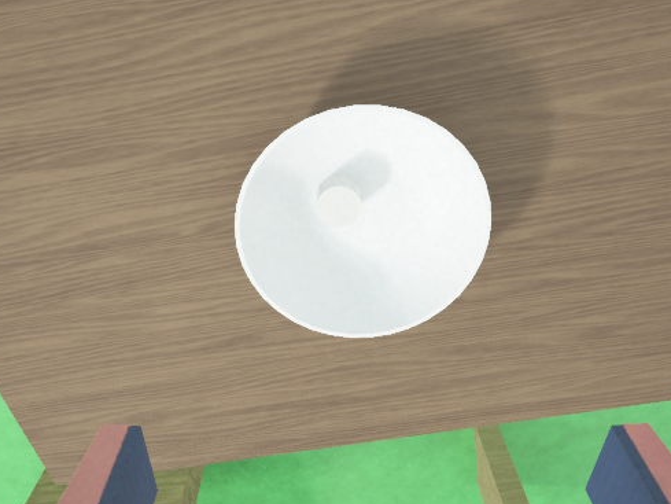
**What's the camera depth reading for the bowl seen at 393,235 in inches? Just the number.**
15.1

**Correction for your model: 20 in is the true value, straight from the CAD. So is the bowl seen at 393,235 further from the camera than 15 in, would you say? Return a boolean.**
True

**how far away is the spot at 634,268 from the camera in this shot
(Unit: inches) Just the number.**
21.2

